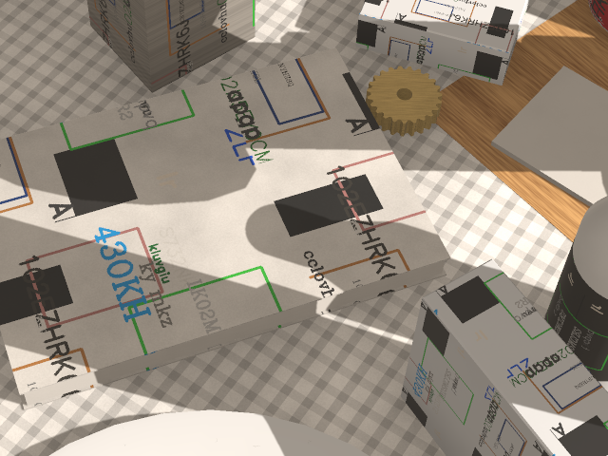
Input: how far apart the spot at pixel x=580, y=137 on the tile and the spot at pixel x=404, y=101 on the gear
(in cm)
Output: 10 centimeters.
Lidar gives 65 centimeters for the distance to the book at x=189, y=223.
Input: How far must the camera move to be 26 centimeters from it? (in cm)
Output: 39 centimeters.
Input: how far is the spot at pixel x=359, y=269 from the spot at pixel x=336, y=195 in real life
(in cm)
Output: 5 centimeters.
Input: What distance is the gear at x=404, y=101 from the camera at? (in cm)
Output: 71 centimeters.
